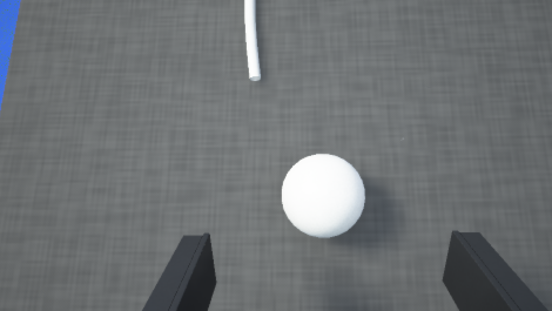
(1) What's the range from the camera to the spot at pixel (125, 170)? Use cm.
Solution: 19cm
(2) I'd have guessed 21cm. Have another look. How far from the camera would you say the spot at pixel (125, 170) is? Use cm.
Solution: 19cm
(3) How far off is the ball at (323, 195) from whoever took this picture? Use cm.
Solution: 13cm
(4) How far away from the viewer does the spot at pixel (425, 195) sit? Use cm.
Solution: 17cm
